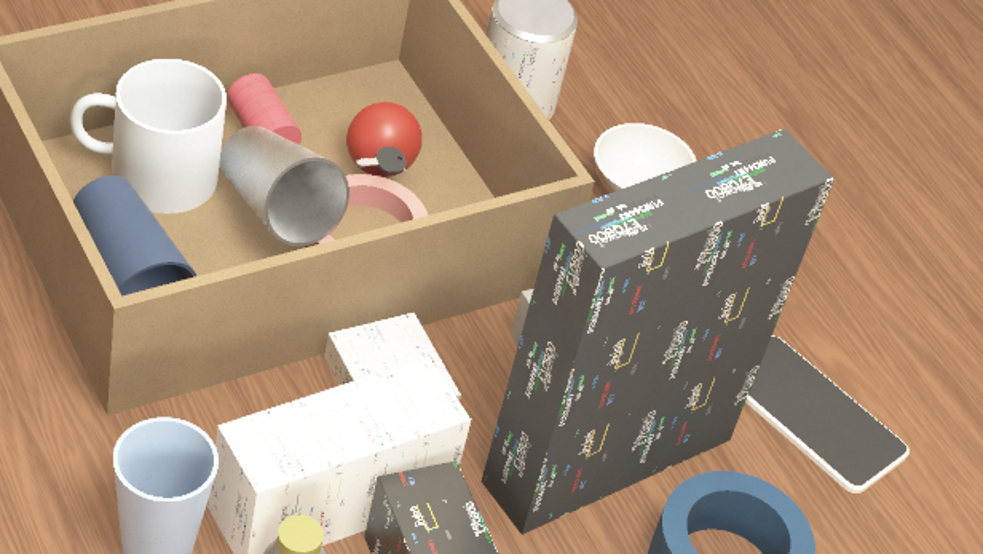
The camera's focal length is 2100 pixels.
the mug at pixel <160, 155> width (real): 0.11 m.
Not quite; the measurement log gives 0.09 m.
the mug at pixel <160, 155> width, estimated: 0.09 m.
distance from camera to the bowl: 1.46 m.
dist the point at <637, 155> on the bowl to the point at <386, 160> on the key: 0.19 m.
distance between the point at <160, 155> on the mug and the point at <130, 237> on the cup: 0.08 m.
